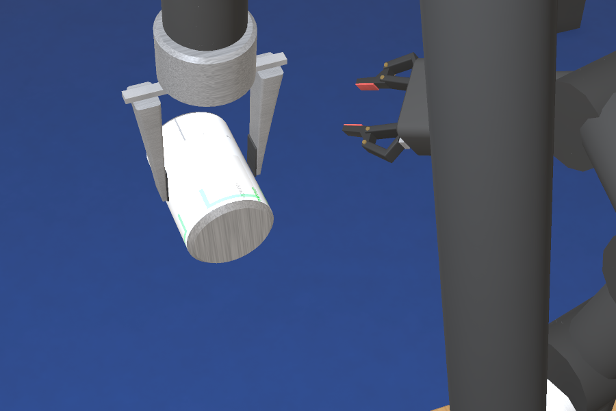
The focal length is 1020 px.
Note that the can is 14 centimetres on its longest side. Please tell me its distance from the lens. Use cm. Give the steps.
Real size ~ 14.0 cm (given)
Opposite edges: (174, 118), (242, 256)
Size in pixels = sqrt((242 - 174)**2 + (256 - 118)**2) = 154 px
Depth = focal length * real size / size in pixels = 1020 * 14.0 / 154 = 92.7 cm
